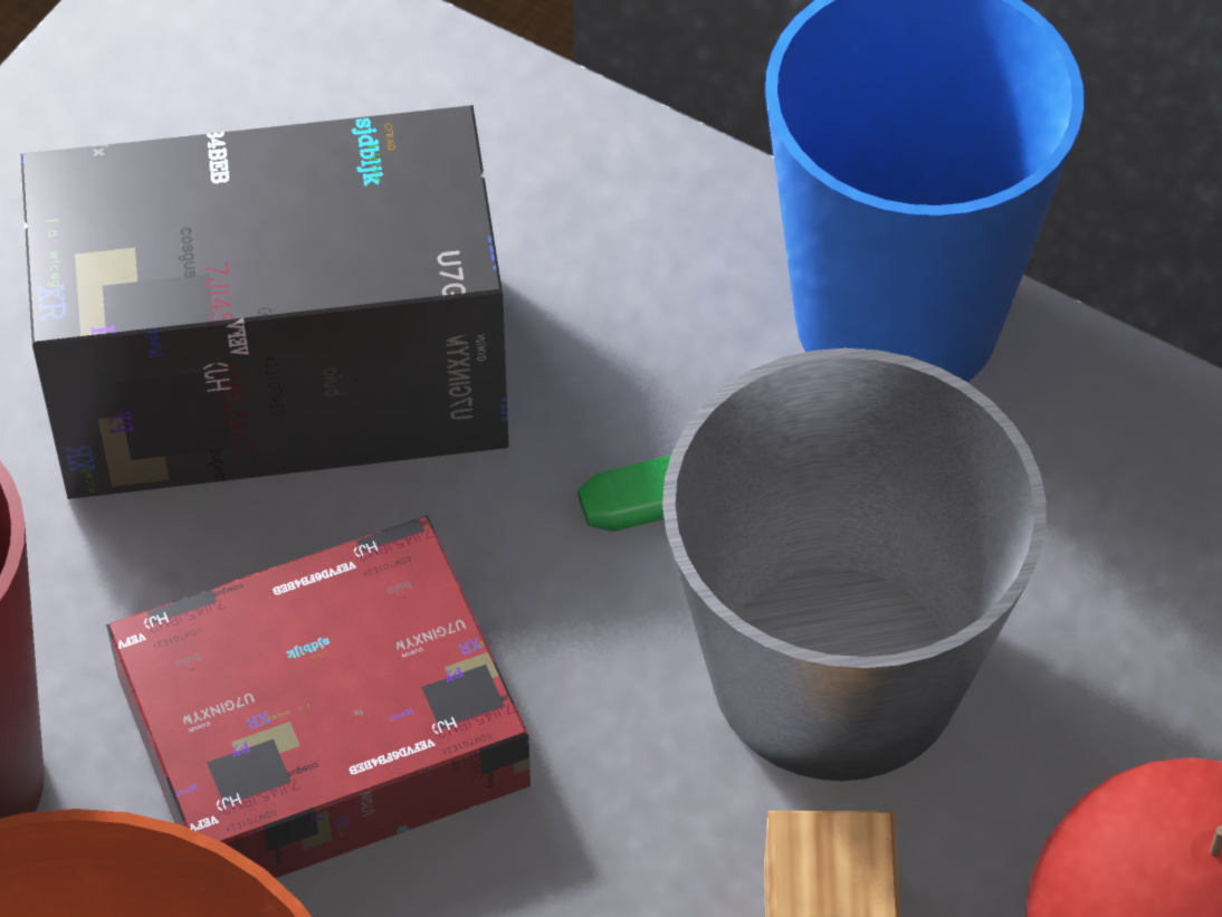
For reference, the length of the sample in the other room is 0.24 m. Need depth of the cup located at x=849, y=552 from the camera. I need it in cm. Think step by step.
Actual size: about 8.9 cm
Endpoints: (670, 460), (993, 642)
Size in the image = sqrt((993 - 670)^2 + (642 - 460)^2) = 371 px
Focal length: about 3450 px
Depth = focal length * actual size / size in the image = 3450 * 8.9 / 371 = 82.8 cm
